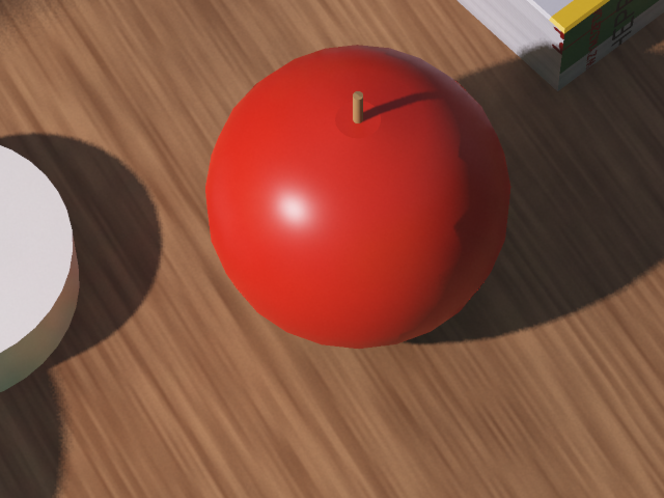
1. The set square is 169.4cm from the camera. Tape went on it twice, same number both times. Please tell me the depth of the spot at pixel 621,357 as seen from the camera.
67.9cm
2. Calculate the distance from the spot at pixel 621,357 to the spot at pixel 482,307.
3.8cm
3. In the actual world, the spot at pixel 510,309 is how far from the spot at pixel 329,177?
8.3cm
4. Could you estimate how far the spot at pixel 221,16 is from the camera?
73.6cm
